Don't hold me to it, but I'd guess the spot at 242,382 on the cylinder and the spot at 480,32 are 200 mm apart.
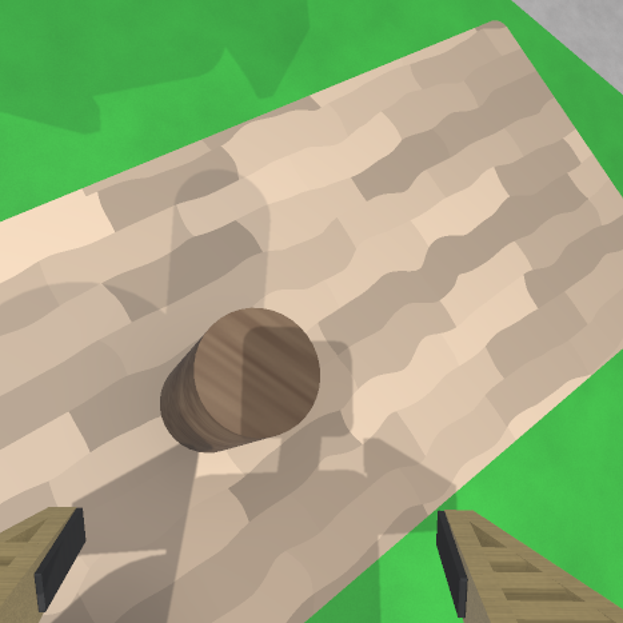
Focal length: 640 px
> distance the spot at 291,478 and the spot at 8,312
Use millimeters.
133
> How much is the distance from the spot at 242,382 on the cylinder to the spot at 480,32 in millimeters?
294
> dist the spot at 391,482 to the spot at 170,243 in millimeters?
145
